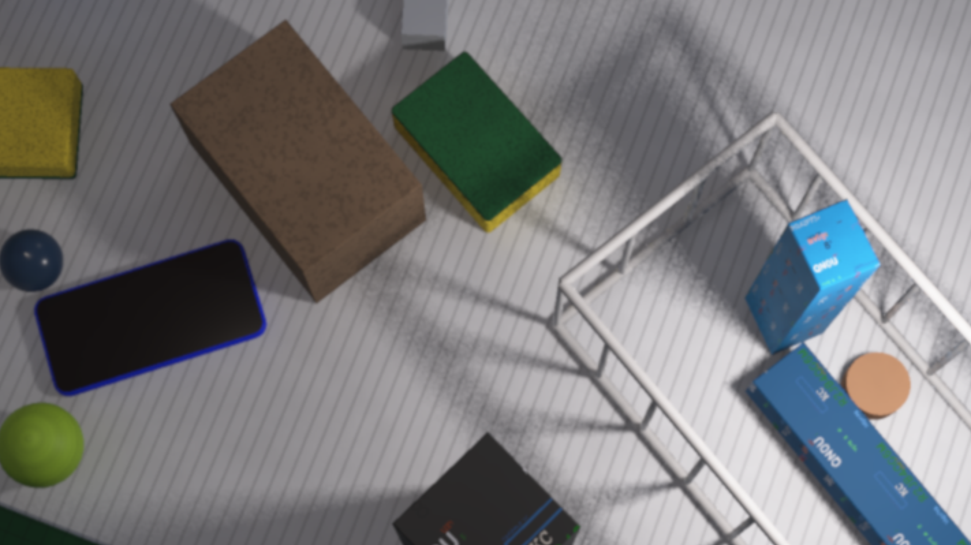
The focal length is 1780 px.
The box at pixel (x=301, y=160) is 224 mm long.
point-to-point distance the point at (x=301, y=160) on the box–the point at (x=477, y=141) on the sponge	176 mm
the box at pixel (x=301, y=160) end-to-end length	224 mm
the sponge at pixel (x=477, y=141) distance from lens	1667 mm
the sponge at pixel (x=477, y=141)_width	99 mm
